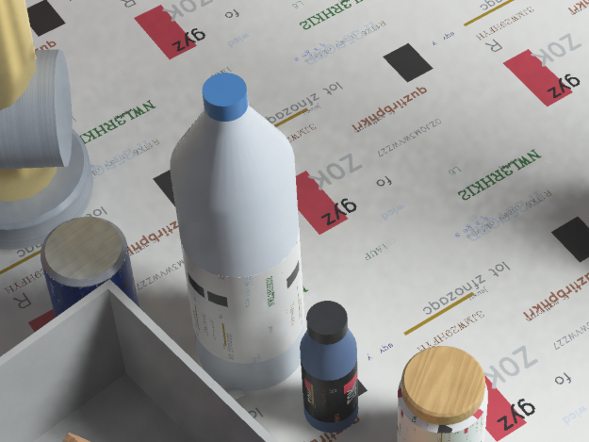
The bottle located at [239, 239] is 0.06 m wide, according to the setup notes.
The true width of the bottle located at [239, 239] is 0.06 m.
